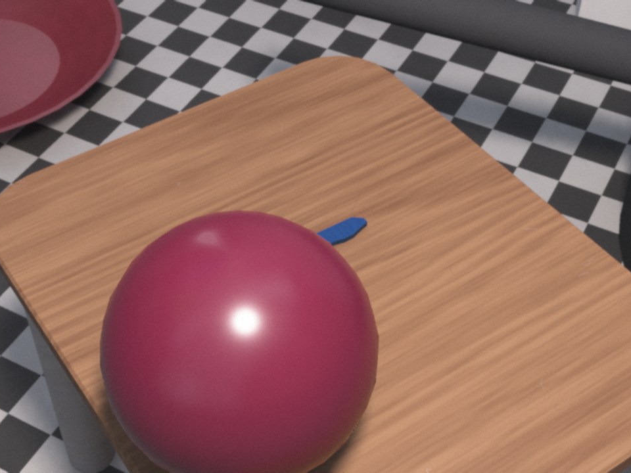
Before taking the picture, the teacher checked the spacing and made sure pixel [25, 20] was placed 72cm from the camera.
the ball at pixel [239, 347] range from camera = 25cm
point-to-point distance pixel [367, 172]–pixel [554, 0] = 41.4cm
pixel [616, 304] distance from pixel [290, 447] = 14.2cm
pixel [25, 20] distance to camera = 72cm
